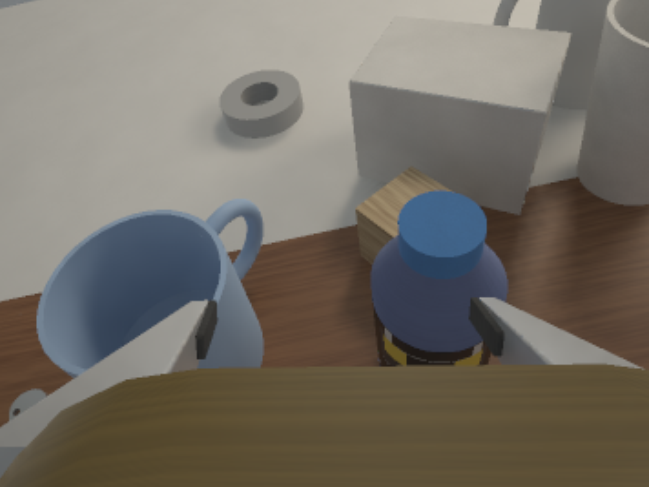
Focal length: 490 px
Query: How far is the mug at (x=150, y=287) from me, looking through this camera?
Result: It's about 11.4 in away.
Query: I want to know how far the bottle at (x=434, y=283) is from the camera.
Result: Around 7 in.
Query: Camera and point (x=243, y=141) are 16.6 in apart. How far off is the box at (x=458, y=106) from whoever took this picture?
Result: 11.3 in.
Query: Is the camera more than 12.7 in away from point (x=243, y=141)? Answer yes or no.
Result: Yes
